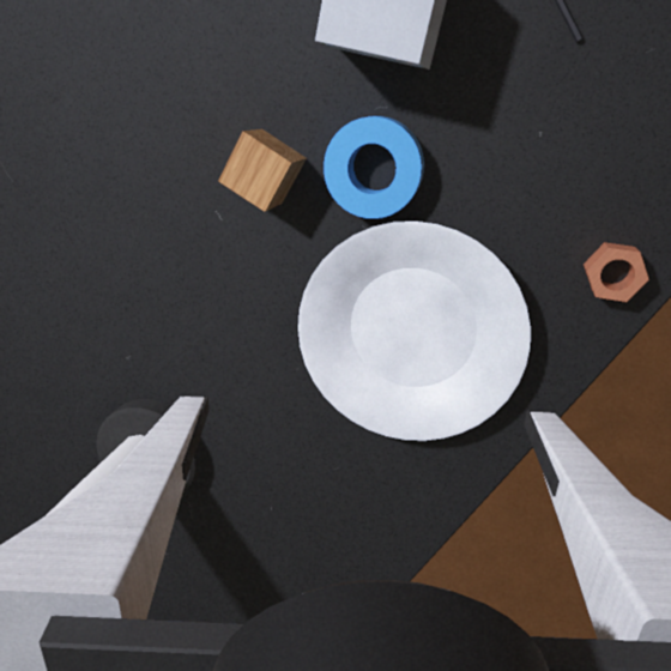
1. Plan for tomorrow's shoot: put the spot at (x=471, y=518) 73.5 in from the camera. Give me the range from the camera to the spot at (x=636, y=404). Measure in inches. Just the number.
53
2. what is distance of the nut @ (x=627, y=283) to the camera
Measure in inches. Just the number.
16
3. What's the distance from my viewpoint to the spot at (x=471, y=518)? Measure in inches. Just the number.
60.2
